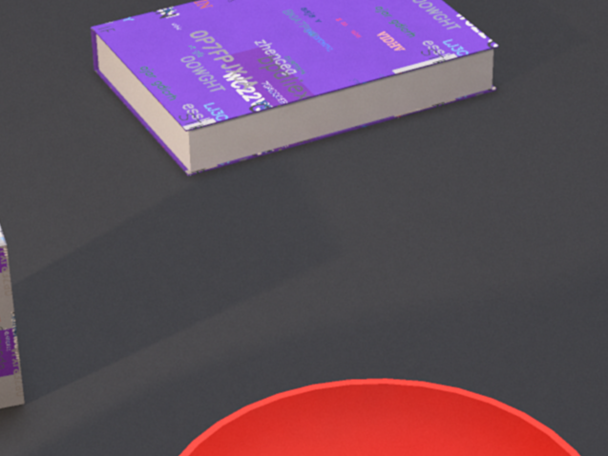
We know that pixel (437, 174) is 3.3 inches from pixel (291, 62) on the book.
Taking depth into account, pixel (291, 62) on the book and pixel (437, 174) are 3.3 inches apart.
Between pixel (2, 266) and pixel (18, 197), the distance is 5.8 inches.
